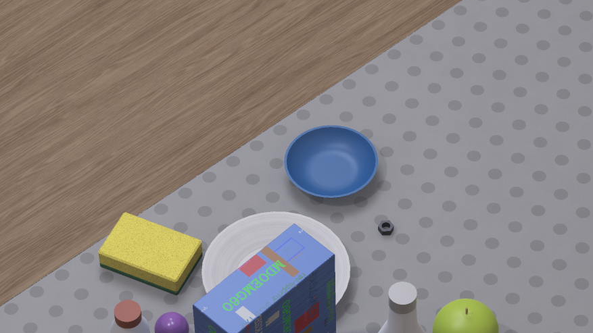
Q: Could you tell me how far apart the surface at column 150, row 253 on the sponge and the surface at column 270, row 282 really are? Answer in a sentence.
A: My estimate is 0.3 meters.
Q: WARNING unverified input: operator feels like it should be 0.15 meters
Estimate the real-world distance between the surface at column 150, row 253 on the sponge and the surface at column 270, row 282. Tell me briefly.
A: Looks like 0.3 meters.
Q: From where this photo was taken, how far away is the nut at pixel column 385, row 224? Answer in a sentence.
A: That's 3.14 meters.
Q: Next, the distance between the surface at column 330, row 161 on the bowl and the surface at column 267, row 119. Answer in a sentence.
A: My estimate is 0.99 meters.
